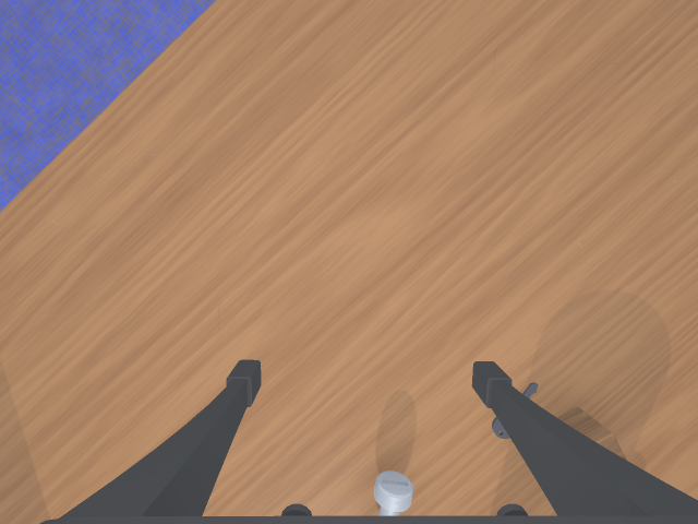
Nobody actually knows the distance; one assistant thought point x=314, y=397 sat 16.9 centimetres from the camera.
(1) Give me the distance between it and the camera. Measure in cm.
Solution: 29.7
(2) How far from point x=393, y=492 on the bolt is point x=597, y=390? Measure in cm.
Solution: 19.1
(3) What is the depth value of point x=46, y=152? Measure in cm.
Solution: 86
